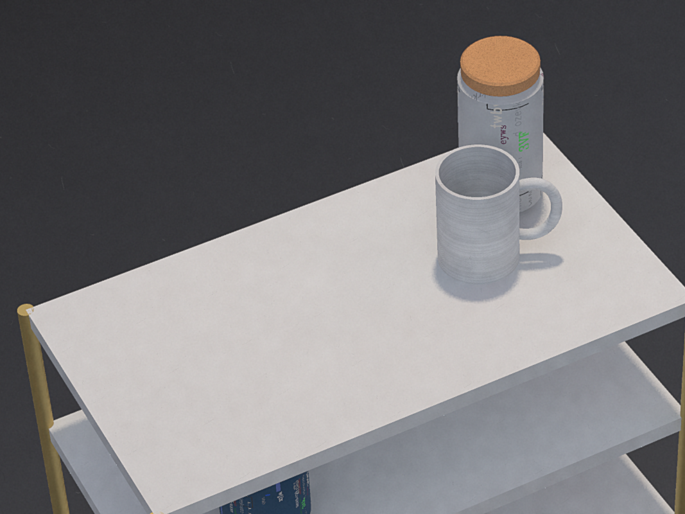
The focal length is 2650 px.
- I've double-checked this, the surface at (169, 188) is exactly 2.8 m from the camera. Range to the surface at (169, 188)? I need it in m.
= 2.8
